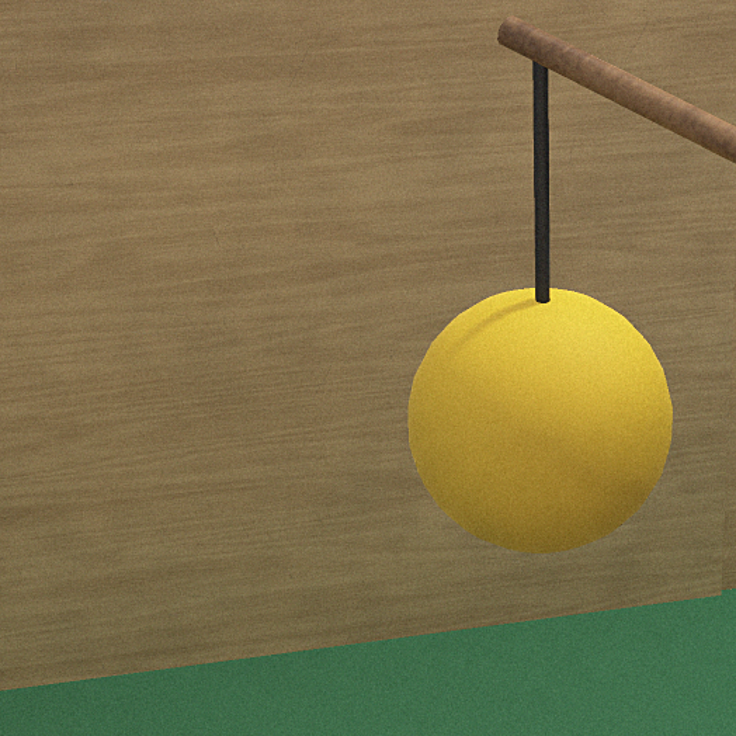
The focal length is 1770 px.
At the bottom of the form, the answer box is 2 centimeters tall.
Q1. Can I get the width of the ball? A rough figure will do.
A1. ~5 centimeters

